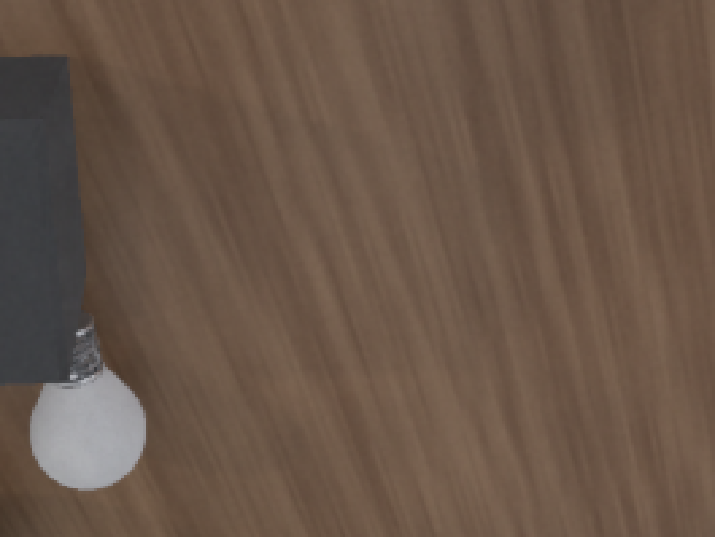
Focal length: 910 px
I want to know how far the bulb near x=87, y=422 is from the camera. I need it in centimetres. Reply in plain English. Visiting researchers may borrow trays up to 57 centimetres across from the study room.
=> Looks like 17.8 centimetres.
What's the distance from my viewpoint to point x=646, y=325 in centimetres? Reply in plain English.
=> Around 22.2 centimetres.
